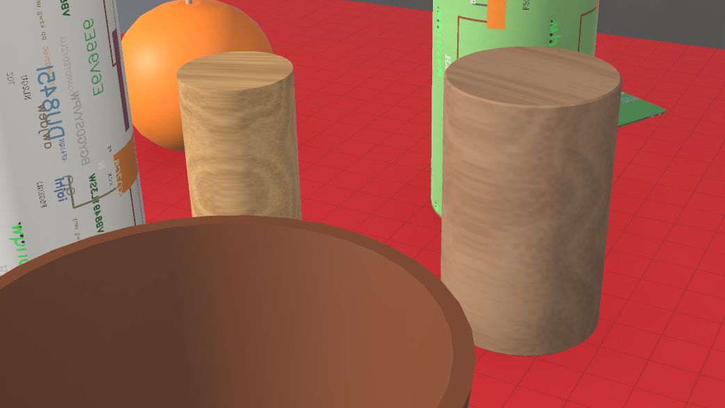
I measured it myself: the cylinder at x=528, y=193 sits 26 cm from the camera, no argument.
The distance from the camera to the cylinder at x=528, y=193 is 26 cm.
